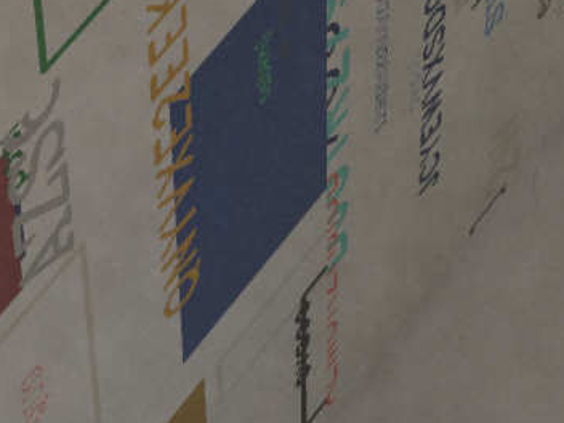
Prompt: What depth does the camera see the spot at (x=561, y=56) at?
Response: The camera is 64.7 centimeters from the spot at (x=561, y=56).

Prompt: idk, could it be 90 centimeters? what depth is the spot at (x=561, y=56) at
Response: Its depth is about 64.7 centimeters.

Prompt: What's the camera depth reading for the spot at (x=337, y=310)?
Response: About 60.5 centimeters.

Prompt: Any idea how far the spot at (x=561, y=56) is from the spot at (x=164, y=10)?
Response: I'd say 17.1 centimeters.

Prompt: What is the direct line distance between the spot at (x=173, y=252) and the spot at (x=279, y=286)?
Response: Roughly 4.8 centimeters.

